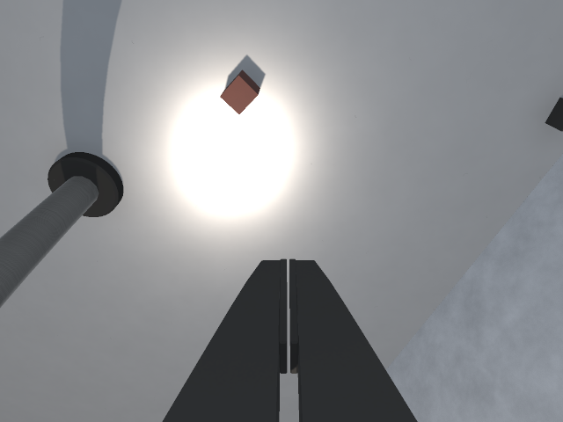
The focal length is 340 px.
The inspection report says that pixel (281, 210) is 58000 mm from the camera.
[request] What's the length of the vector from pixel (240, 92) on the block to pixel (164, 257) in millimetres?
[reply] Somewhere around 294 mm.
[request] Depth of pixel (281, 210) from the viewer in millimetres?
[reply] Roughly 483 mm. The 58000 mm figure must have the wrong number or unit.
